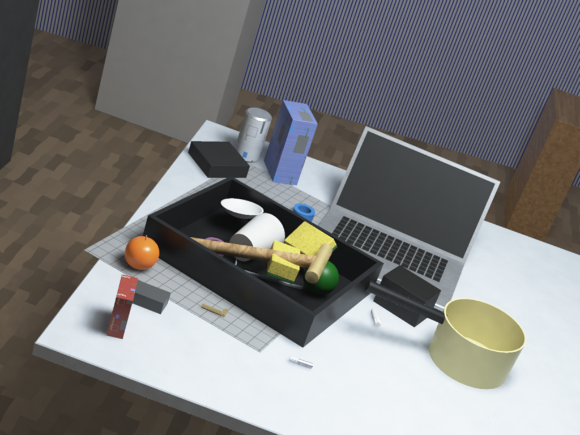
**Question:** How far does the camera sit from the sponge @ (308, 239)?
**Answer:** Close to 2.1 m.

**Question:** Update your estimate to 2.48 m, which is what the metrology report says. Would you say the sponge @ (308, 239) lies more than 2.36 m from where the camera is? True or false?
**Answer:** True

